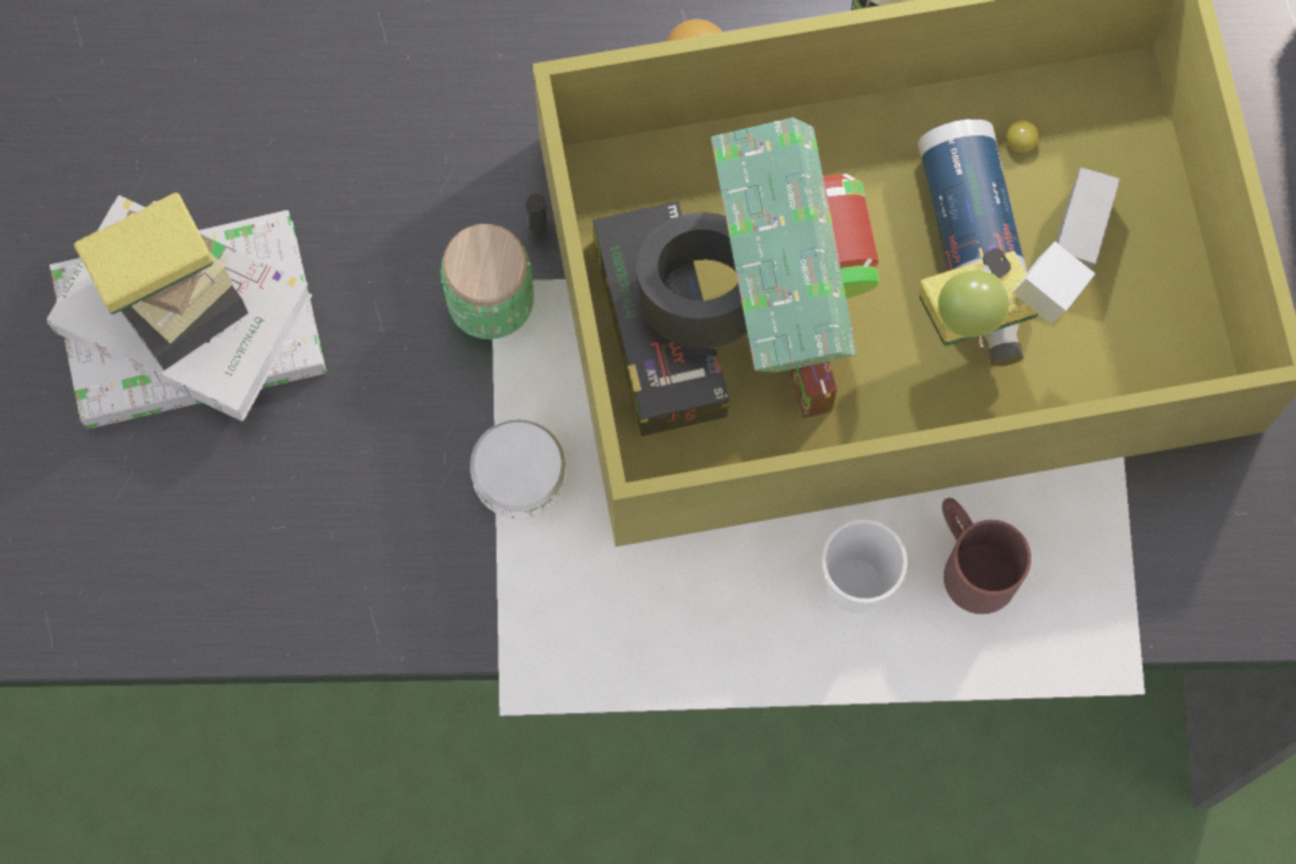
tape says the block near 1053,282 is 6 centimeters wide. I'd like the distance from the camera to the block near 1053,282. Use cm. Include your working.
Real size ~ 6.0 cm (your figure)
Opposite edges: (1033, 267), (1073, 299)
Size in the image = sqrt((1073 - 1033)**2 + (299 - 267)**2) = 51 px
Focal length ~ 2600 px
Distance from the camera = focal length * real size / size in the image = 2600 * 6.0 / 51 = 305.9 cm
